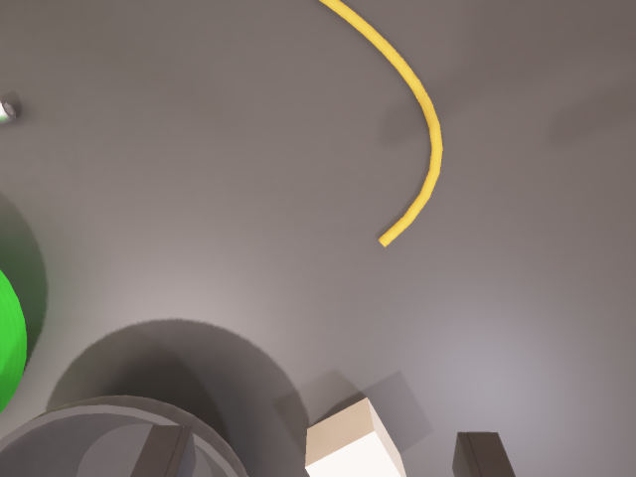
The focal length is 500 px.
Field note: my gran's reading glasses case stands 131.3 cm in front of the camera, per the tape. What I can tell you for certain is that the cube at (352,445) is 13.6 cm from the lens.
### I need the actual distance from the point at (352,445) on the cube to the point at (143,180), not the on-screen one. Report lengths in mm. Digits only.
97

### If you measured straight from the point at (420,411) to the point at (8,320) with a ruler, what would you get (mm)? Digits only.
128

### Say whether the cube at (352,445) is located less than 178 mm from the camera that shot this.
yep

